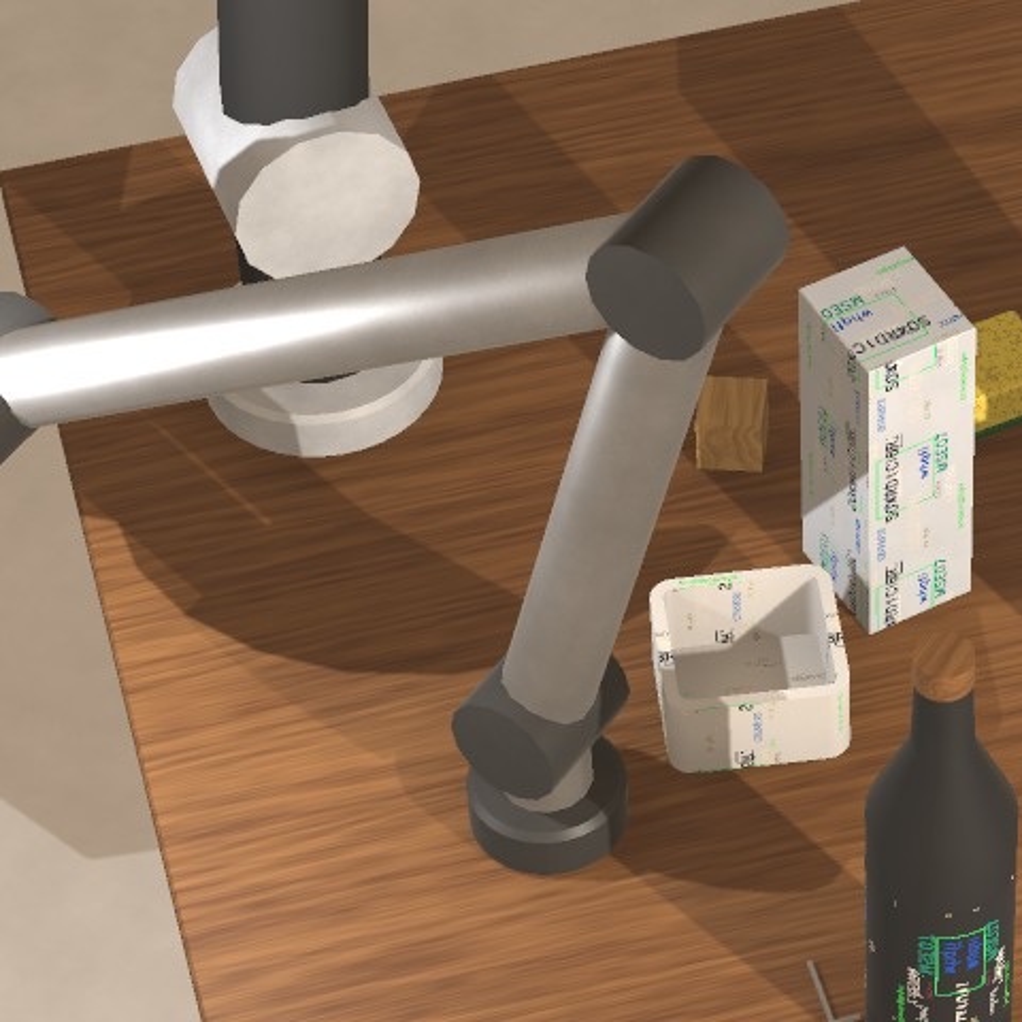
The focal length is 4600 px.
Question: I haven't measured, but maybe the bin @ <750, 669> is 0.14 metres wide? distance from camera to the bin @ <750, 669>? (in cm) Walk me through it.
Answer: Actual span ≈ 10.4 cm
Opposite edges: (657, 678), (845, 657)
Span in pixels = sqrt((845 - 657)^2 + (678 - 657)^2) = 189 px
Distance = focal length * actual span / span in pixels = 4600 * 10.4 / 189 = 253.1 cm
